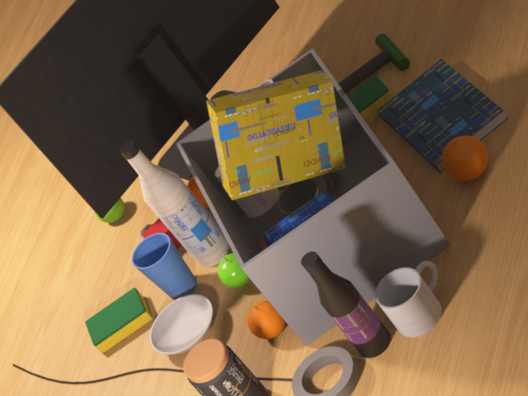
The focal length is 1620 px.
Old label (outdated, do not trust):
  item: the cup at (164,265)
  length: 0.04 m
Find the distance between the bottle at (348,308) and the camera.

approximately 2.58 m

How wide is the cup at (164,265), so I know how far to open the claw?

approximately 0.07 m

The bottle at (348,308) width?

approximately 0.06 m

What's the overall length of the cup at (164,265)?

approximately 0.13 m

